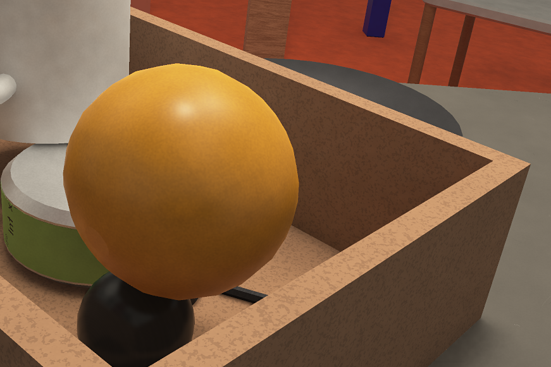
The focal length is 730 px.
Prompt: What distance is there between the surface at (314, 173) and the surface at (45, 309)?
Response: 13.4 centimetres

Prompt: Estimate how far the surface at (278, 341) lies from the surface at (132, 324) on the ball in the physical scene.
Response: 7.1 centimetres

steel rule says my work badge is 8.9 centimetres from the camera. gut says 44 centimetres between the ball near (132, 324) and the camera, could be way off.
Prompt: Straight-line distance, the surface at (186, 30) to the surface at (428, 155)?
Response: 15.4 centimetres

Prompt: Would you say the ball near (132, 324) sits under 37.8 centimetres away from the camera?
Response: yep

